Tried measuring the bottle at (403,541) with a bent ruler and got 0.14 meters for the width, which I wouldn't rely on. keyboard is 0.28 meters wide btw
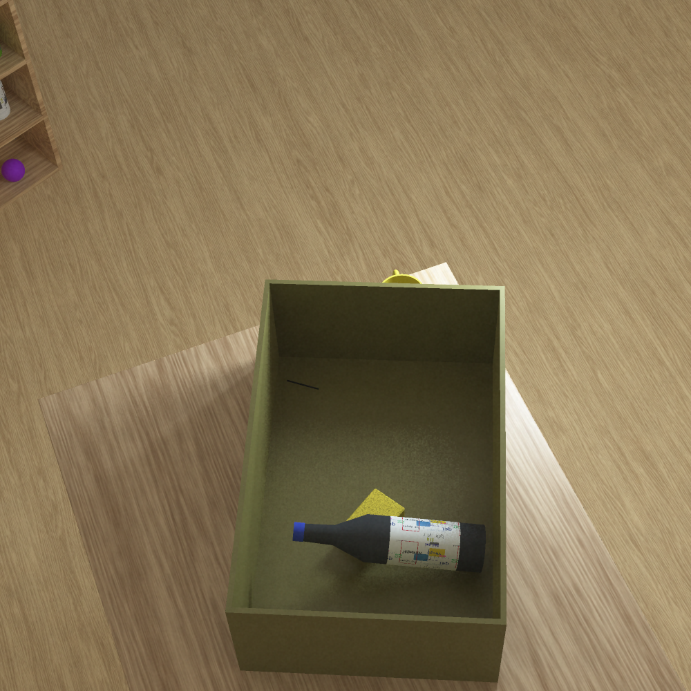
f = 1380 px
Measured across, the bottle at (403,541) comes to 0.08 meters.
